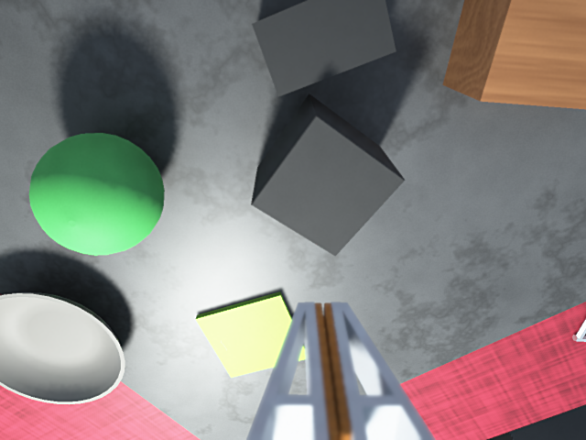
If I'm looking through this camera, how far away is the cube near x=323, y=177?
approx. 7 in
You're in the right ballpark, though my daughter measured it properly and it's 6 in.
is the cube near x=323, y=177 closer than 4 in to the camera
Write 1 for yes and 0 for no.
0
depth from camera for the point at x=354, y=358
approx. 3 in
